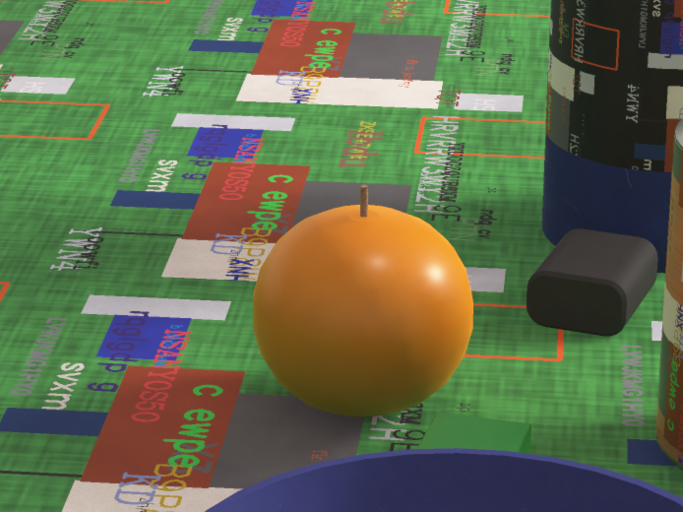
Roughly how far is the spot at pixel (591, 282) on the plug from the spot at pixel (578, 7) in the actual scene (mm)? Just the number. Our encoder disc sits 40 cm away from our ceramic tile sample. 108
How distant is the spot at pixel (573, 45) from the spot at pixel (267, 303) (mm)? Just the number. 189
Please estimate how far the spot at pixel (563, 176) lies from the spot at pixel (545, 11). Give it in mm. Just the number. 314
